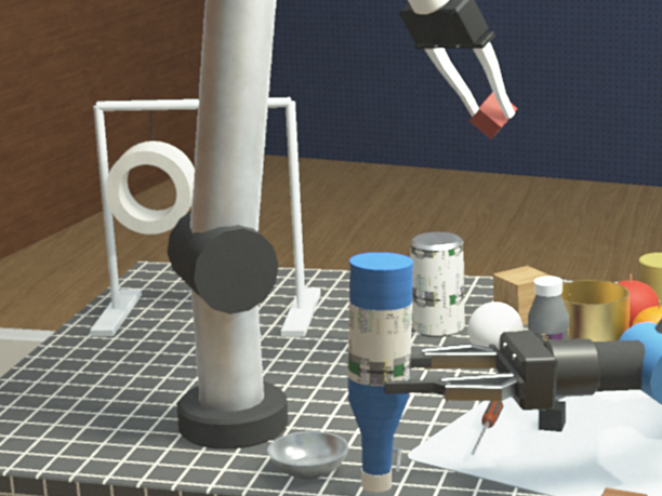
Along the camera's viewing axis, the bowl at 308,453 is 1.7 m out.
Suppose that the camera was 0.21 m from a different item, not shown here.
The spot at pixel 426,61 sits 5.5 m from the camera.
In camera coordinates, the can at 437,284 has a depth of 2 m.
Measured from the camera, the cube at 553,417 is 1.7 m away.
